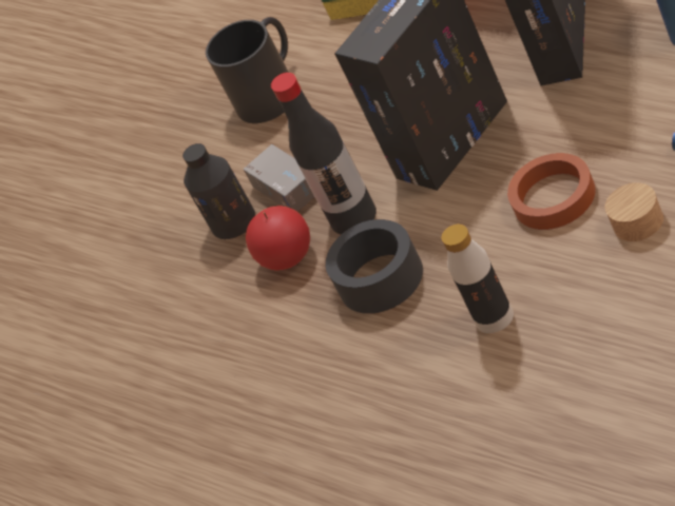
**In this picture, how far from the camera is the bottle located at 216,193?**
2.8 metres

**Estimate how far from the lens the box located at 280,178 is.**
2.84 metres

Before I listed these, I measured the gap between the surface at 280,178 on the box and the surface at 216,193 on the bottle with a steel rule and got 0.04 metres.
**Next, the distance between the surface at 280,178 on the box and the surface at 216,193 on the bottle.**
0.04 metres

